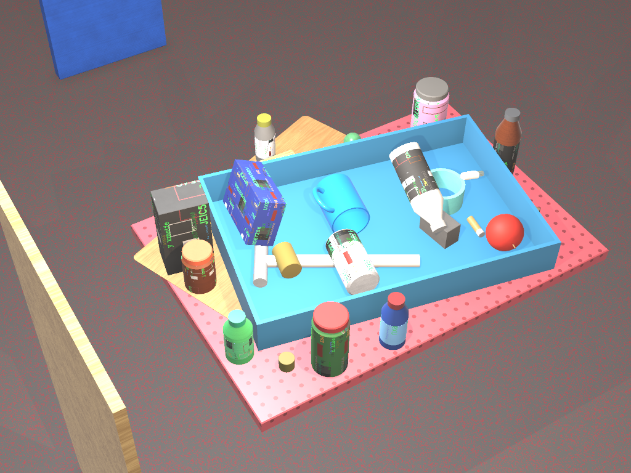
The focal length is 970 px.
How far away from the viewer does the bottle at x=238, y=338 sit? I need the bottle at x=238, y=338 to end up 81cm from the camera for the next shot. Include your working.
Real size ≈ 5.0 cm
Opposite edges: (224, 337), (253, 336)
Apparent size = √((253 − 224)² + (337 − 336)²) = 29 px
Depth = focal length × real size / apparent size = 970 × 5.0 / 29 = 167.2 cm
